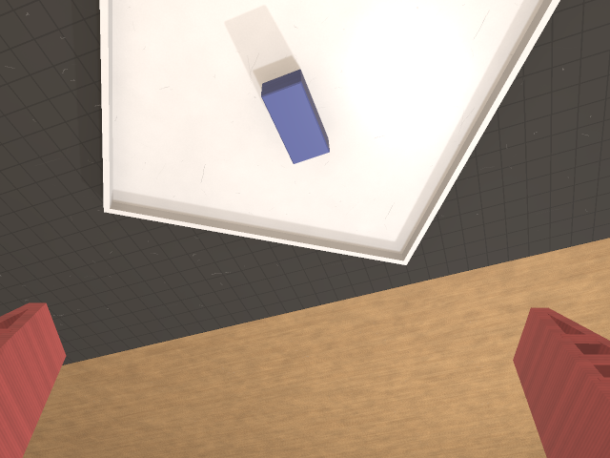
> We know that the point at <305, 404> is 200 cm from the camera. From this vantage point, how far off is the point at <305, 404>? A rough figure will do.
200 cm.
